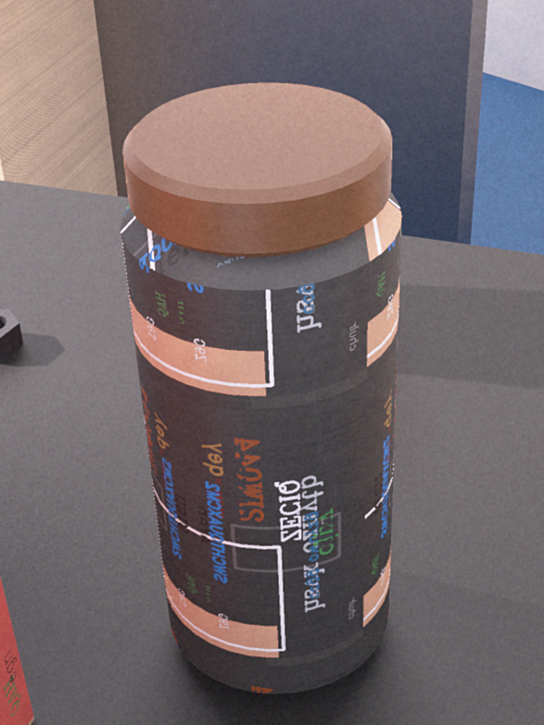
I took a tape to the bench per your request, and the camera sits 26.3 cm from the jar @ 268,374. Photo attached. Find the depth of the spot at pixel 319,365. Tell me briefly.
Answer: The camera is 26.5 cm from the spot at pixel 319,365.
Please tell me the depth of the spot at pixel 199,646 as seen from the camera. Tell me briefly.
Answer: The depth is 32.6 cm.
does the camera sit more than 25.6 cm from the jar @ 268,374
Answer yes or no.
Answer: yes
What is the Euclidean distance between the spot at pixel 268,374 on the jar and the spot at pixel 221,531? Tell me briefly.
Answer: 5 cm
